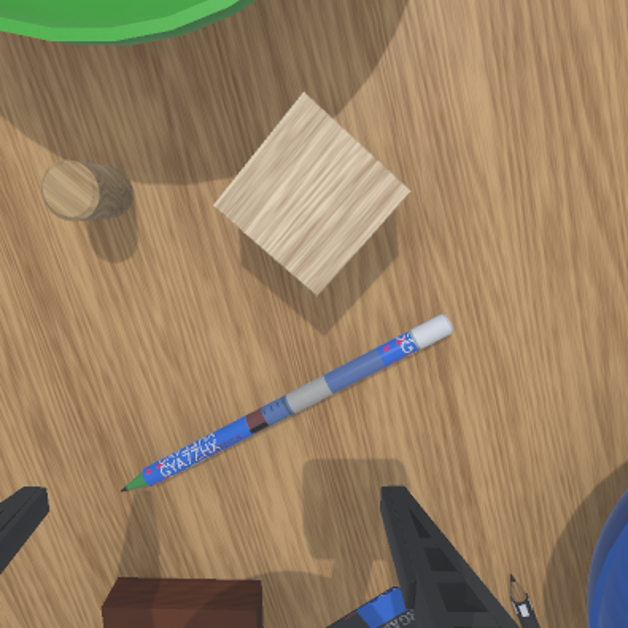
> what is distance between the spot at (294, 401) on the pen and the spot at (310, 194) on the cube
~0.083 metres
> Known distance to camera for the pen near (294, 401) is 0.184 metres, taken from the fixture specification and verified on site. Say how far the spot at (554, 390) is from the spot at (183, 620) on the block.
~0.163 metres
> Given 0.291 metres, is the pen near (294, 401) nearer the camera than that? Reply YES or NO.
YES
